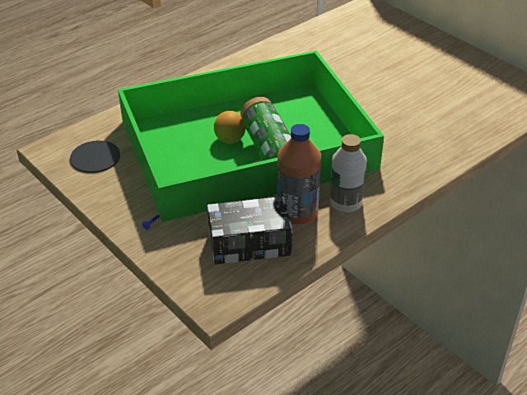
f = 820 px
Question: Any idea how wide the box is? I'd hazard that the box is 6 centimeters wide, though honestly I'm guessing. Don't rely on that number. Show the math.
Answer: Distance ≈ 126.0 cm
Endpoints: (209, 234), (291, 225)
Apparent size = √((291 - 209)² + (234 - 225)²) = 82 px
Actual size = distance · apparent size / focal length = 126.0 · 82 / 820 = 12.6 cm
